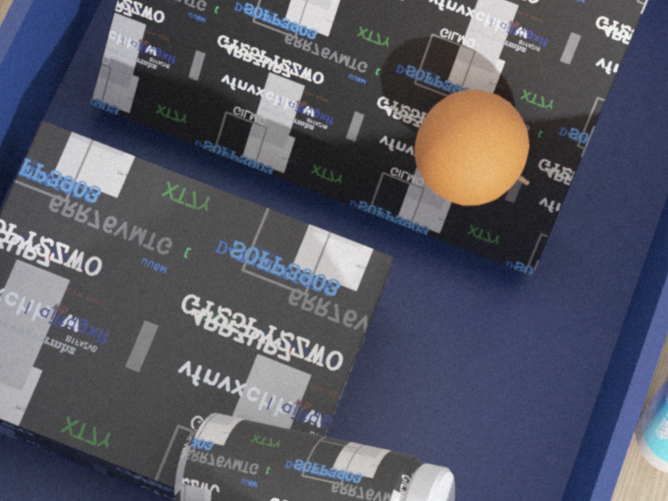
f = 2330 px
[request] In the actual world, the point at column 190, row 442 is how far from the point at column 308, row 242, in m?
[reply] ~0.15 m
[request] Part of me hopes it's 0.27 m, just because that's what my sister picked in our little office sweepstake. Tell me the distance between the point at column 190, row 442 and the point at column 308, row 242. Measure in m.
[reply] ~0.15 m
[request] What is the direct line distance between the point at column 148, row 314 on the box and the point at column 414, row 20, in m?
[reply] ~0.23 m
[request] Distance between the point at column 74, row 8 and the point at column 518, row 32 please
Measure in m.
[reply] ~0.28 m
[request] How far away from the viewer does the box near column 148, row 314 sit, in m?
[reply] ~1.32 m
